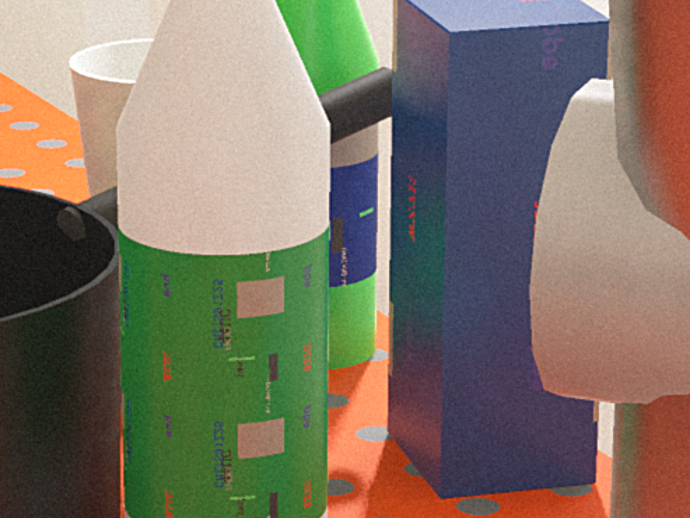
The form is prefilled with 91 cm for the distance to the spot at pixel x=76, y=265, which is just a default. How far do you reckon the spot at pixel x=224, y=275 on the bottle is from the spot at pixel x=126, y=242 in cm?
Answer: 4
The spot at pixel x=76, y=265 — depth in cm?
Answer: 117
